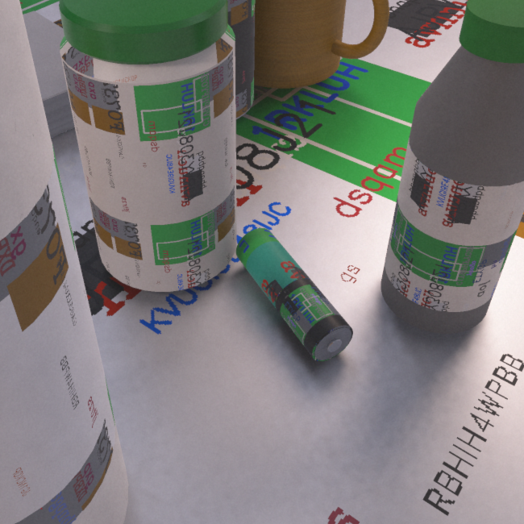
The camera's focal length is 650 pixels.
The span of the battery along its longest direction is 72 millimetres.
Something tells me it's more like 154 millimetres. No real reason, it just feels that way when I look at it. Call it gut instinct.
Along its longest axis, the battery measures 72 millimetres.
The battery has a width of 20 millimetres.
